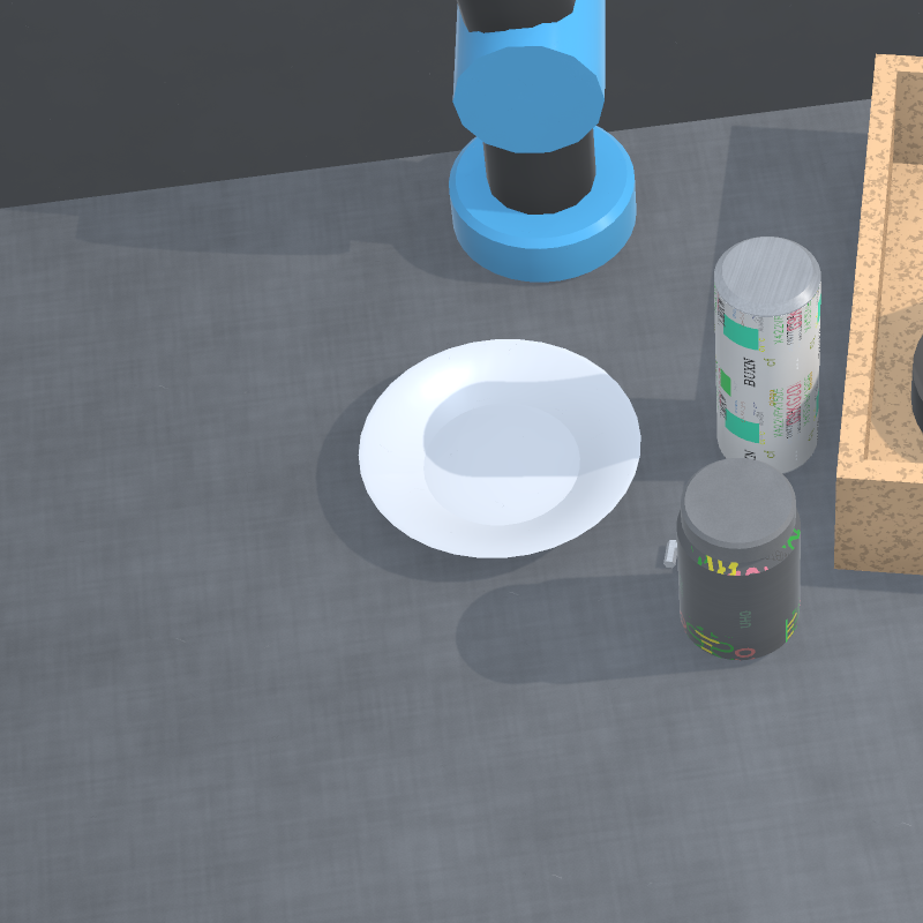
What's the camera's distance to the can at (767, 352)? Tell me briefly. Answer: About 1.52 metres from the camera.
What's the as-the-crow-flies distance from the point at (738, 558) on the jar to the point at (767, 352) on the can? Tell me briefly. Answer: 0.12 metres or so.
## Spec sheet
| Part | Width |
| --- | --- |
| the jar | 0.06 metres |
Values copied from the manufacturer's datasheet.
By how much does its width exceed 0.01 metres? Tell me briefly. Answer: That would be 0.05 metres.
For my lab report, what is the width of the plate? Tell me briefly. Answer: 0.15 metres wide.
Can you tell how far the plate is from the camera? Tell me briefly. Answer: Depth: 1.63 metres.
